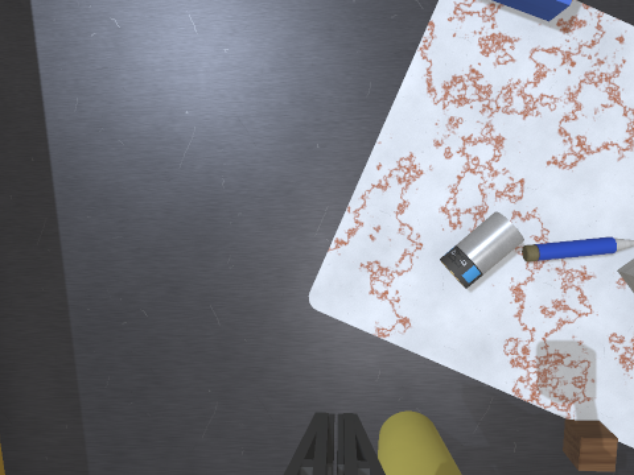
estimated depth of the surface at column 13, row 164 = 16.1 inches
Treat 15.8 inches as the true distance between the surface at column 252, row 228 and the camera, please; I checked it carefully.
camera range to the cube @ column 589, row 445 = 14.7 inches
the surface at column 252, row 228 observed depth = 15.8 inches
